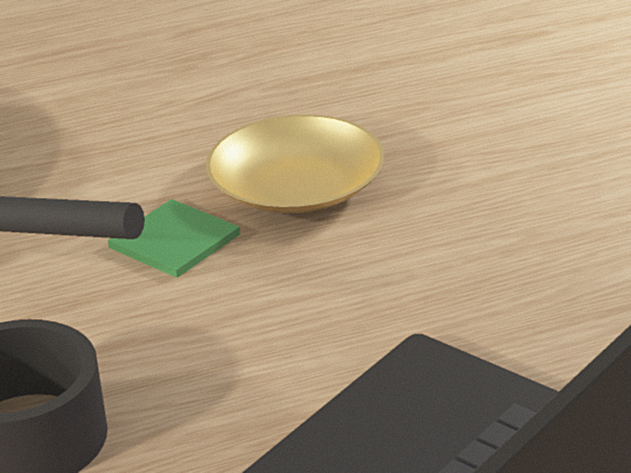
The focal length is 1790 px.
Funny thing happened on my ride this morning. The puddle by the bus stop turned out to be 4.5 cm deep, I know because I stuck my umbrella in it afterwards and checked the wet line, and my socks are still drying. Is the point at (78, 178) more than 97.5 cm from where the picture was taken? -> Yes.
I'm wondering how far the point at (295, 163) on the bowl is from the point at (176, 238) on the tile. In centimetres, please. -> 11.7 cm.
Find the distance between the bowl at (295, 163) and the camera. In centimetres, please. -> 121.7 cm.
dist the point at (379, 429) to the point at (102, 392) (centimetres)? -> 15.3 cm.
